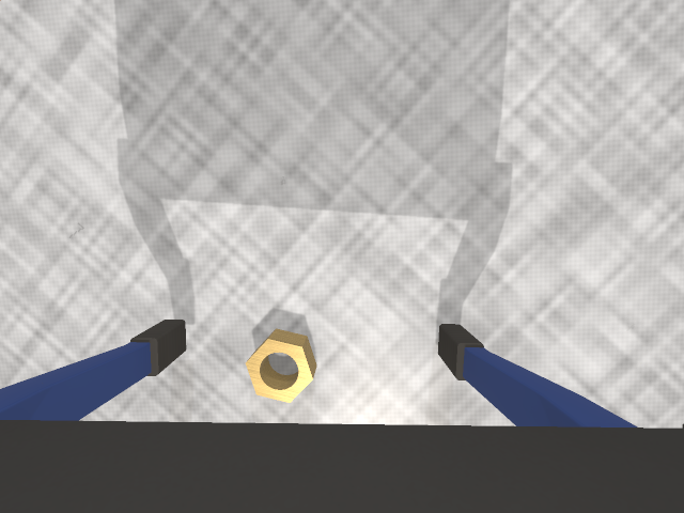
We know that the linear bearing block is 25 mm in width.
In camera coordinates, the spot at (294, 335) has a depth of 150 mm.
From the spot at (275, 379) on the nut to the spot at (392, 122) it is 123 mm.
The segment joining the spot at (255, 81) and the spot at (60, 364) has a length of 163 mm.
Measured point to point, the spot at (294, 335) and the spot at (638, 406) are 156 mm apart.
